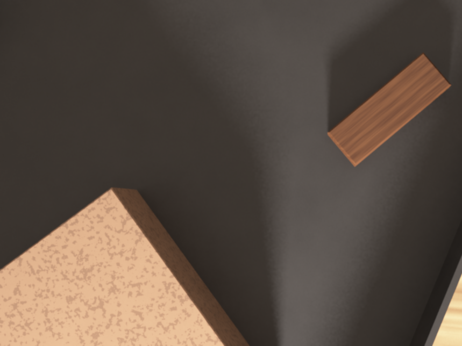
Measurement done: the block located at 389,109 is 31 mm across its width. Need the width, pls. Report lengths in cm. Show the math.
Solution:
Actual size ≈ 3.1 cm (your figure)
Answer: 3.1 cm
